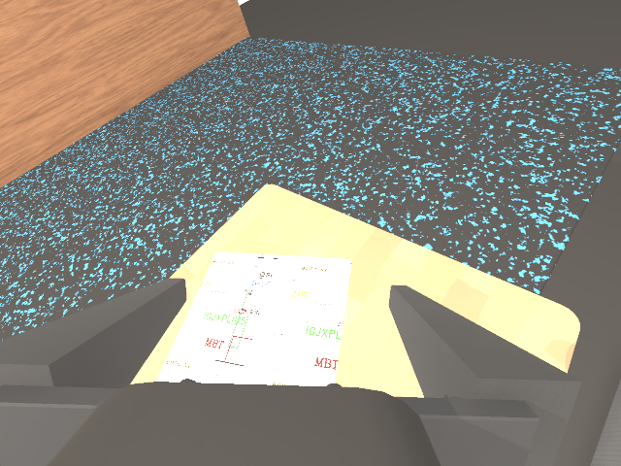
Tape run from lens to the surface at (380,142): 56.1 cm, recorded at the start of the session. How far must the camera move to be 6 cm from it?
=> 50.1 cm
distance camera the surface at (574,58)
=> 177.1 cm
